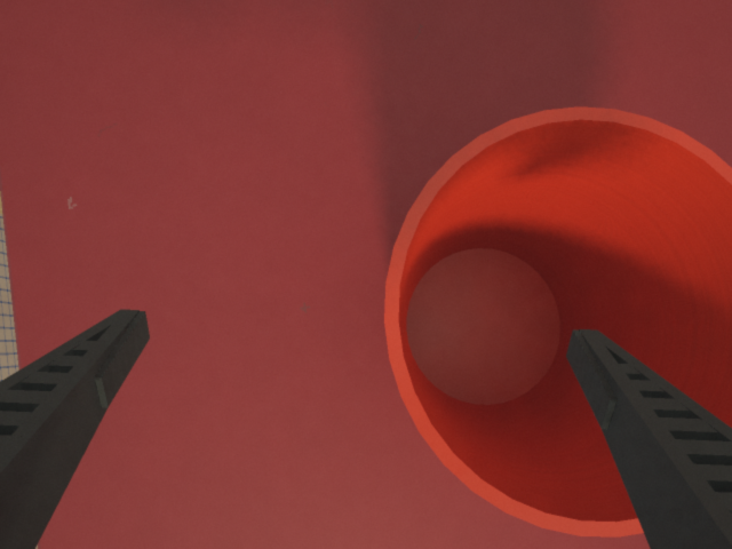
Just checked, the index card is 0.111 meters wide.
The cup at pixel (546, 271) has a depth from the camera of 0.211 meters.
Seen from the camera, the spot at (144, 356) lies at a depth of 0.208 meters.
